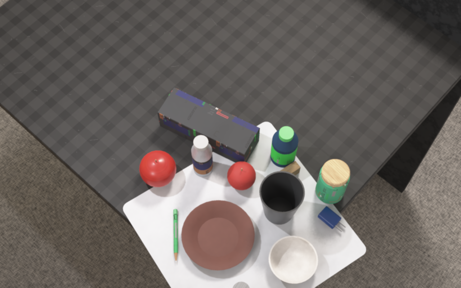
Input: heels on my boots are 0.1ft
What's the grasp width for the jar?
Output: 0.2ft
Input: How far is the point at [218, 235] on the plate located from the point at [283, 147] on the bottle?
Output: 0.7ft
